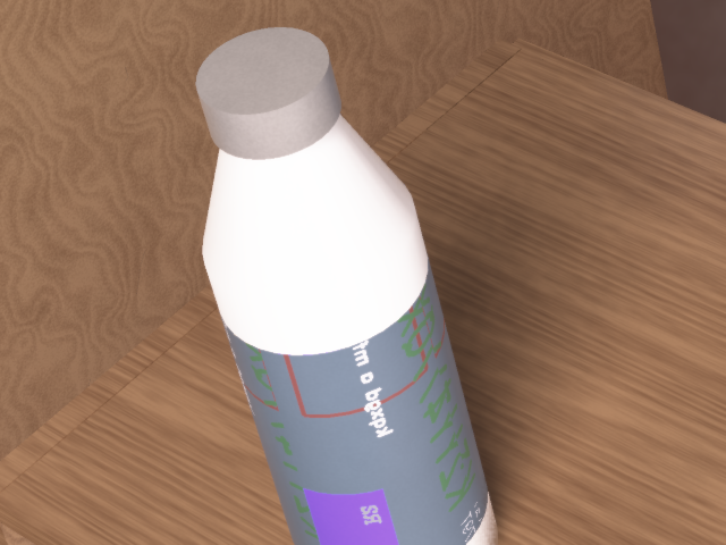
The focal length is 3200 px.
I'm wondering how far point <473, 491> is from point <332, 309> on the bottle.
82mm
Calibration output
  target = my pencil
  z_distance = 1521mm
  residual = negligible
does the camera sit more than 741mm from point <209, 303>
Yes
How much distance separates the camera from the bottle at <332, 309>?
716mm
